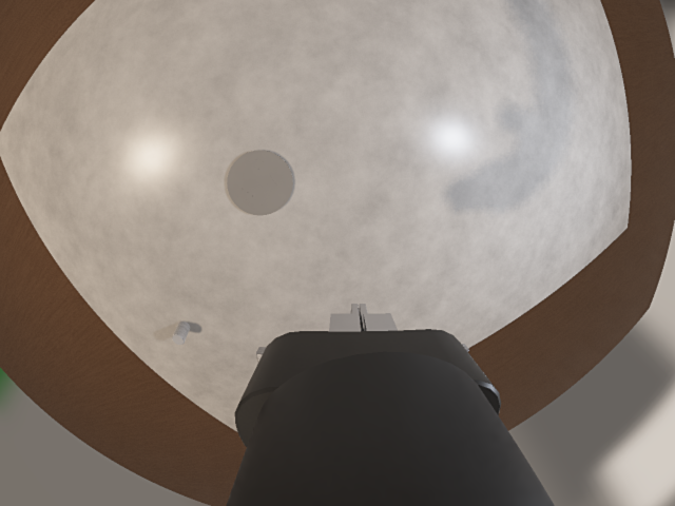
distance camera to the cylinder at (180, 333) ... 39.2 centimeters
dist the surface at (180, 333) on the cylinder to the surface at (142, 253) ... 14.4 centimeters
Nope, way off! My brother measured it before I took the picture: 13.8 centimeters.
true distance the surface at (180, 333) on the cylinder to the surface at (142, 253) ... 13.8 centimeters
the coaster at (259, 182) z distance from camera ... 32.3 centimeters
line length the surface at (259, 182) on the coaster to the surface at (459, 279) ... 35.1 centimeters
